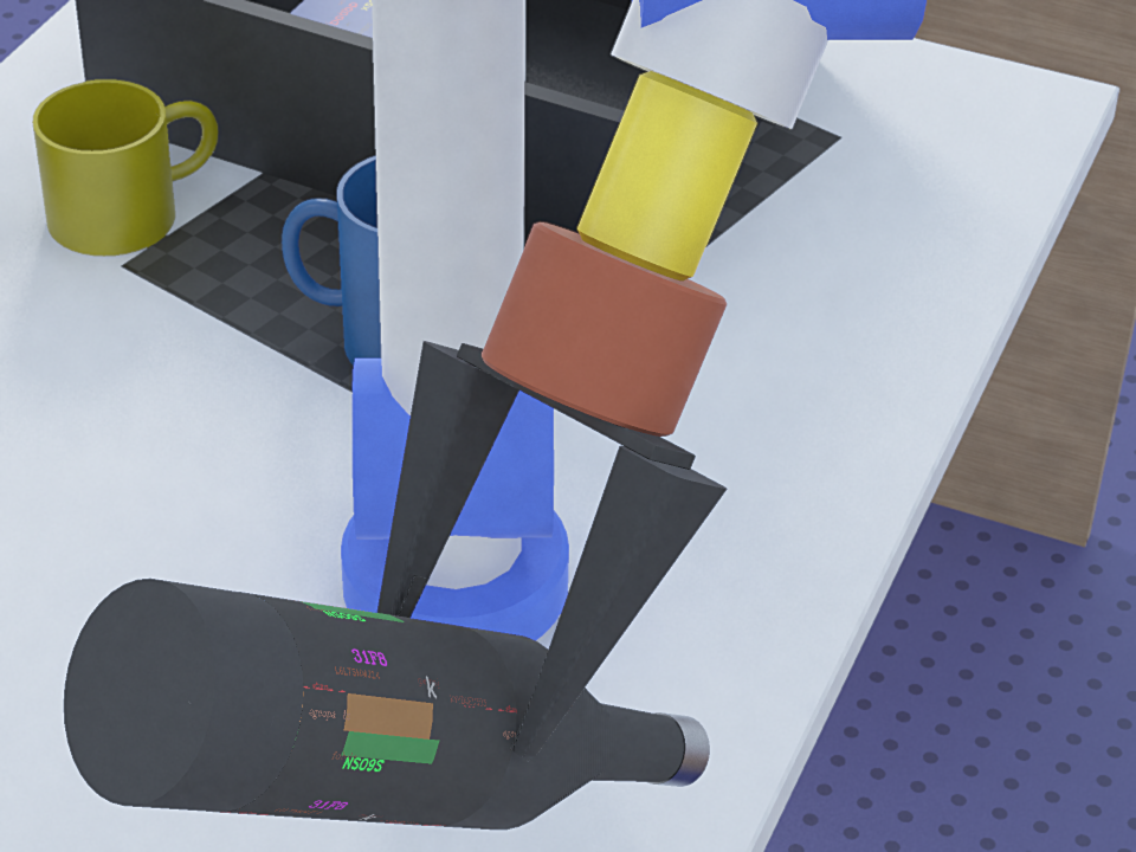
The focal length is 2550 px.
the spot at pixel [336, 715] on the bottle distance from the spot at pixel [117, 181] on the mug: 29.7 inches
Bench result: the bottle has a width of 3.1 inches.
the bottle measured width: 3.1 inches
